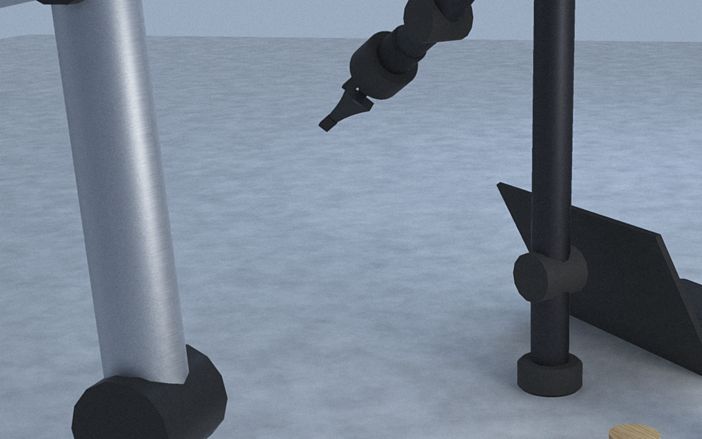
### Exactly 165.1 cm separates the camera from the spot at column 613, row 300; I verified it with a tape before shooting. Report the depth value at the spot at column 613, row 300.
165.1 cm

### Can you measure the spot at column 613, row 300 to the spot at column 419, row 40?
43.4 cm

